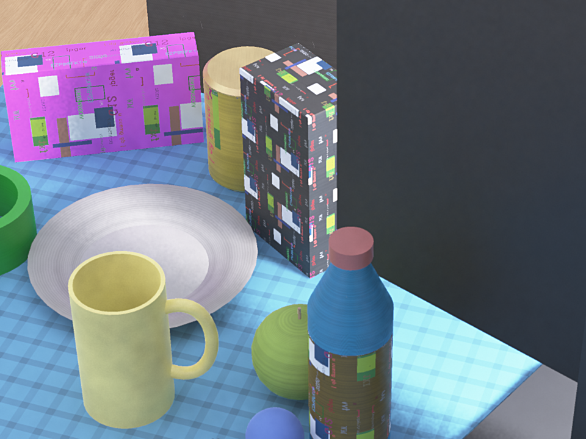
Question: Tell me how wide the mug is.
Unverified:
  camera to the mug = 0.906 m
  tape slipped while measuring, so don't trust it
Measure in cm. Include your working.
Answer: Distance ≈ 122.5 cm
Opposite edges: (76, 345), (215, 327)
Apparent size = sqrt((215 - 76)^2 + (345 - 327)^2) = 140 px
Focal length ≈ 1680 px
True size = distance * apparent size / focal length = 122.5 * 140 / 1680 = 10.2 cm
